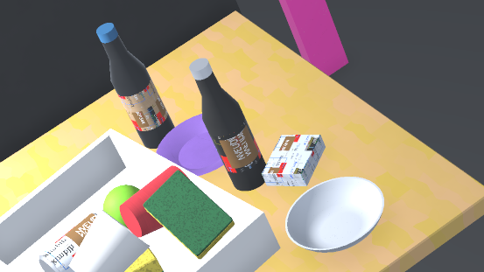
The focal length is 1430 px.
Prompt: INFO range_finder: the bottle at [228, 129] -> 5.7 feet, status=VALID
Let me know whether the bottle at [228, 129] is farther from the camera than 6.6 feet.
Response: No

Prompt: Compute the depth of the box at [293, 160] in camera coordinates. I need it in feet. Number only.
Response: 5.8

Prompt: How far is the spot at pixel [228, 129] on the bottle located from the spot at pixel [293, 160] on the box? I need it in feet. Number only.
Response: 0.3

